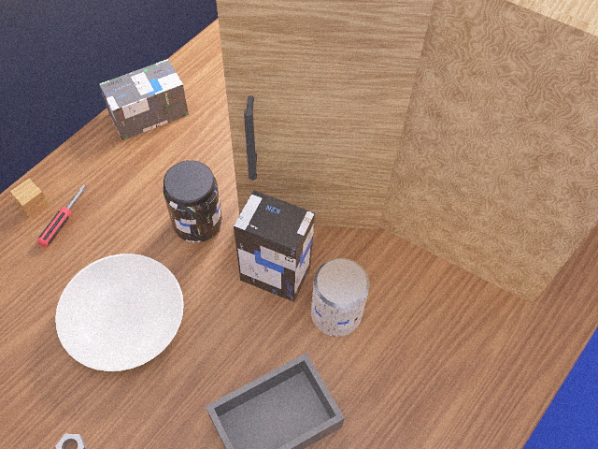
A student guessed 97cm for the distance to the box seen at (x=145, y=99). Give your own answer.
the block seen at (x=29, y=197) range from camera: 103.5cm
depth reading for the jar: 94.2cm
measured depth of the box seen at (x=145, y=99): 108.5cm
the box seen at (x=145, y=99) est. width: 12.5cm
